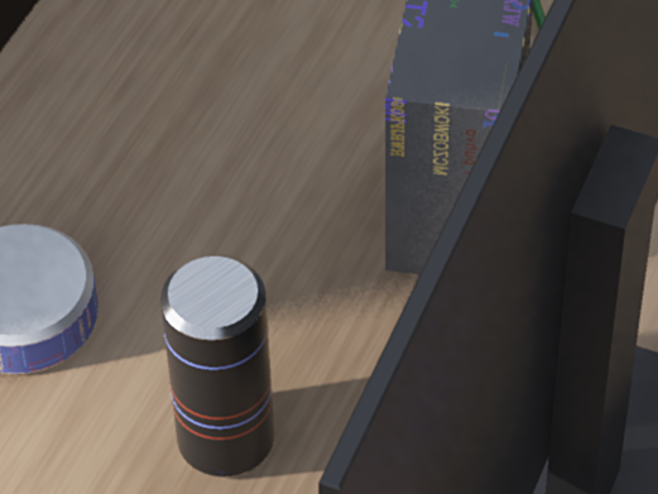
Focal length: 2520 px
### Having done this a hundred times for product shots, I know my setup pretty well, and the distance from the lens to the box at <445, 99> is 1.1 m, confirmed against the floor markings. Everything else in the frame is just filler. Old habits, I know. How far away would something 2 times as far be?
2.2 m.

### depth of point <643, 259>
About 0.99 m.

